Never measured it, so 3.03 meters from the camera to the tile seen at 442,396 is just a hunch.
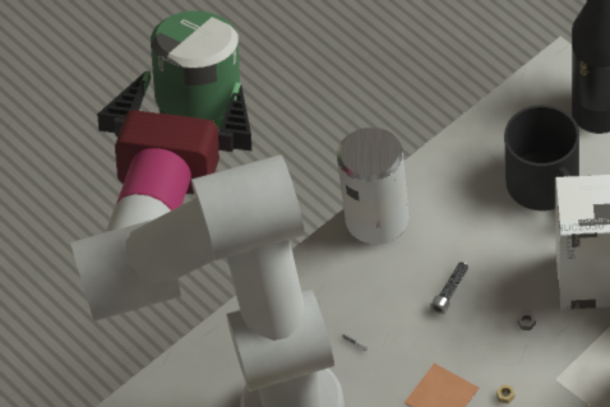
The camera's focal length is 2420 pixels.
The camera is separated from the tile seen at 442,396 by 2.41 meters.
